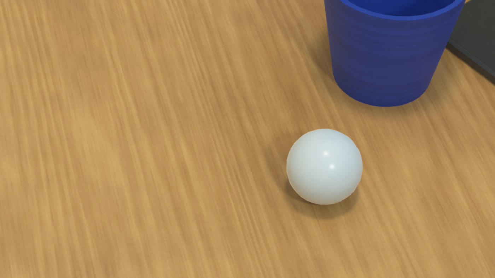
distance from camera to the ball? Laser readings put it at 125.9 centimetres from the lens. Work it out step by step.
Distance ~ 125.9 cm (given)
Answer: 125.9 cm
